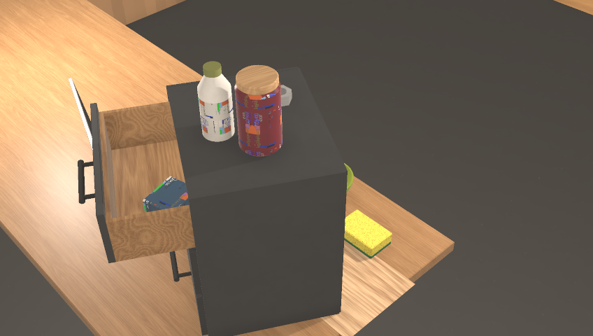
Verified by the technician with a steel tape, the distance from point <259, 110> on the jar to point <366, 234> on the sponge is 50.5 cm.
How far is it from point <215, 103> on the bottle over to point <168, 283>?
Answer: Roughly 46.9 cm
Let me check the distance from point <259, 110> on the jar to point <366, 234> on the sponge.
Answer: 50.5 cm
